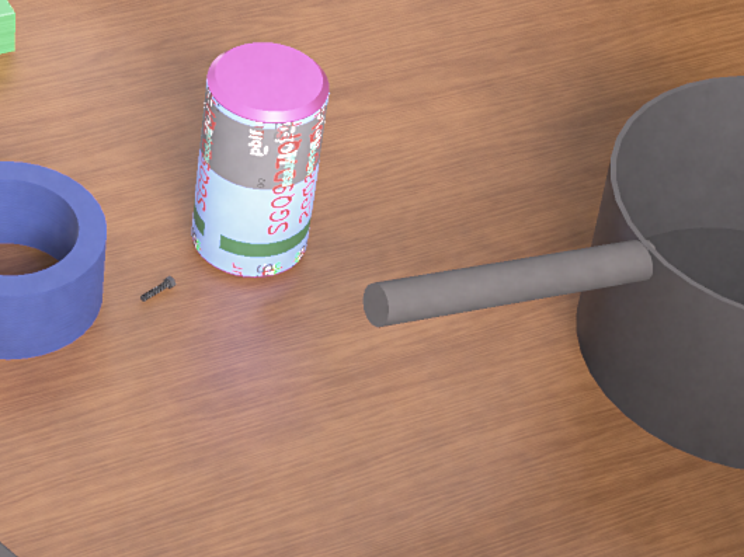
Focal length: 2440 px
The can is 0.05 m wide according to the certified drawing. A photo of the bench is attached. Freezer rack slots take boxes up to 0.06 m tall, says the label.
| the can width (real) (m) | 0.05 |
